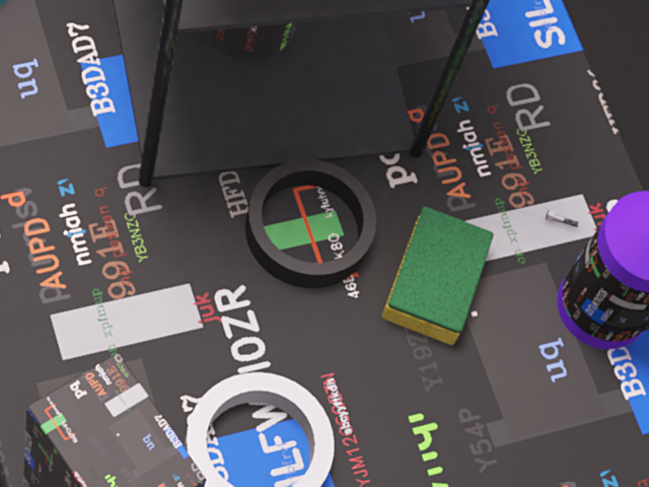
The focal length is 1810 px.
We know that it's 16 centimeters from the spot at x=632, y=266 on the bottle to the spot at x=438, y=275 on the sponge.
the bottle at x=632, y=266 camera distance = 132 centimeters
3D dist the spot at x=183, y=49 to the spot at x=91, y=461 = 45 centimeters
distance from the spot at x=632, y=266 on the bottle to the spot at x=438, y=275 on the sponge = 16 centimeters
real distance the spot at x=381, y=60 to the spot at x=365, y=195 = 14 centimeters
